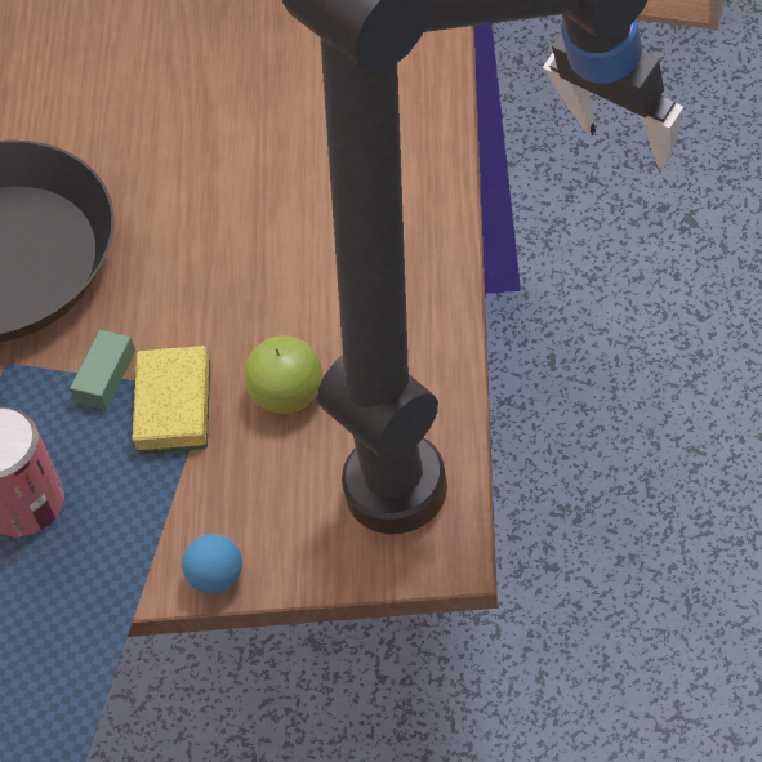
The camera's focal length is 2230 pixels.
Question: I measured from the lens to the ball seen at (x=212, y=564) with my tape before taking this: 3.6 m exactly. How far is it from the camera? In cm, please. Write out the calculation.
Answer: Depth = 360.0 cm (your figure)
No estimate is needed, so the answer is 360.0 cm.
